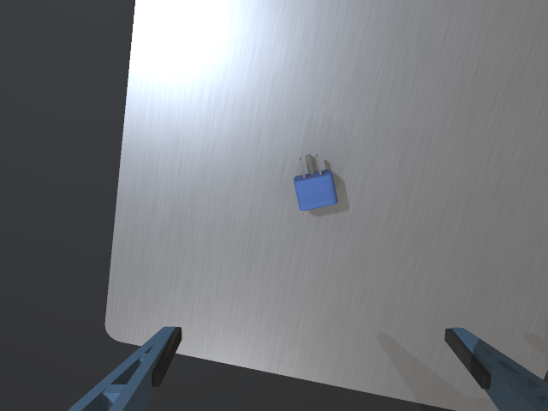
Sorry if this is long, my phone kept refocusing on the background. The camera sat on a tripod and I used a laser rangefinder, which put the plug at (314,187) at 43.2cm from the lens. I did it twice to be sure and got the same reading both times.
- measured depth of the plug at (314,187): 43.2cm
